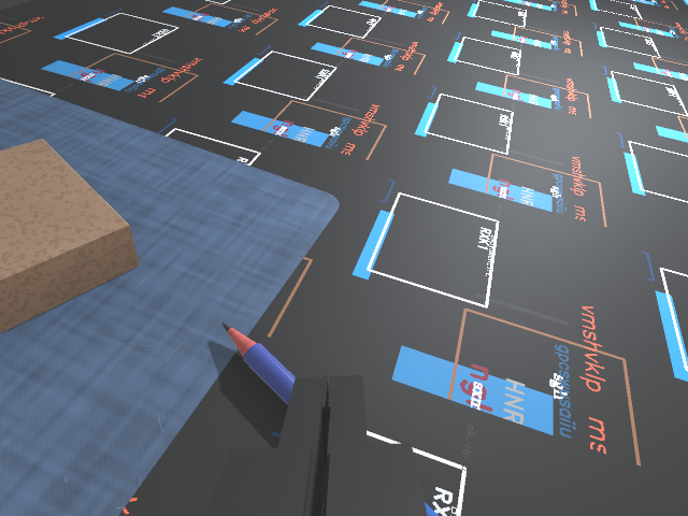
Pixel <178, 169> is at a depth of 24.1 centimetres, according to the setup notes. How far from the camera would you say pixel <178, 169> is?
24.1 centimetres

